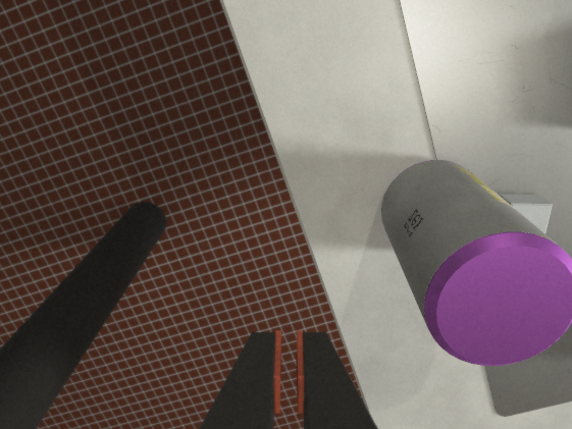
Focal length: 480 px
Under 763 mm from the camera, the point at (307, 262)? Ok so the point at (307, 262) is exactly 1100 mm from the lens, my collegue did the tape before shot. No
